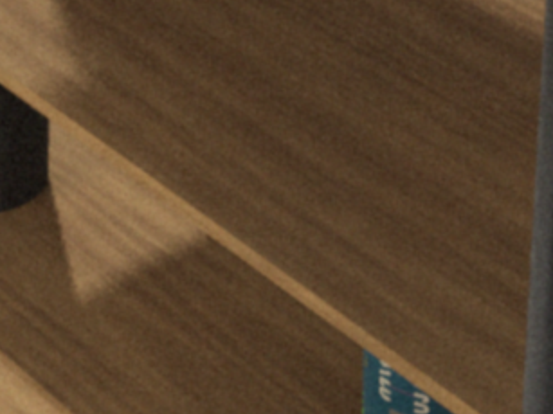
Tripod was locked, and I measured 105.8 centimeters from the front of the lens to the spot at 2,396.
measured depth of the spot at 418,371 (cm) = 59.8
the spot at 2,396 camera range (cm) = 105.8
